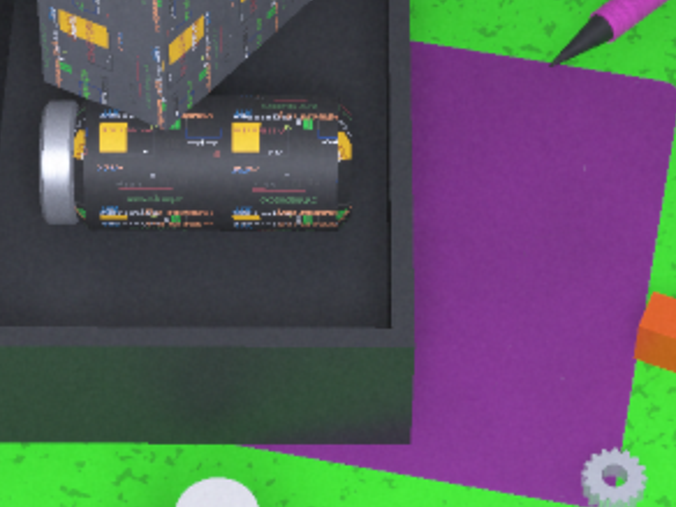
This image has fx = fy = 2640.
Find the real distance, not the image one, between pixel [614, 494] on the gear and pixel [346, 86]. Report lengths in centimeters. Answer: around 26 centimeters
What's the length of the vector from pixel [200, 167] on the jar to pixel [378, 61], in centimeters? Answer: around 14 centimeters
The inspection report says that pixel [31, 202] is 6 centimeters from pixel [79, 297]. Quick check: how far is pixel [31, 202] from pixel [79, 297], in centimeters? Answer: 6 centimeters
